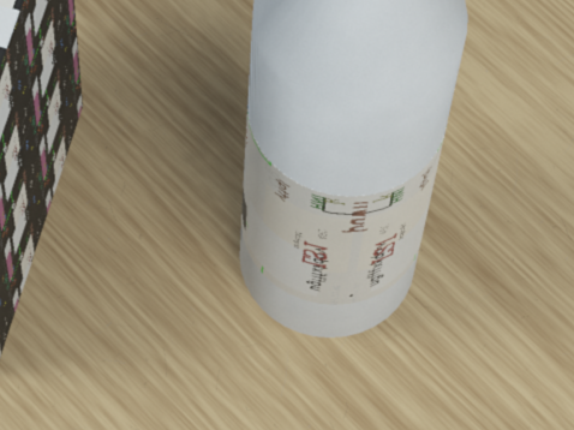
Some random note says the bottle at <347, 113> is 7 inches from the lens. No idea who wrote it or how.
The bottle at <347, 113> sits 35.1 inches from the camera.
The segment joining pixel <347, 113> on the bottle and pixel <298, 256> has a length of 5.7 inches.
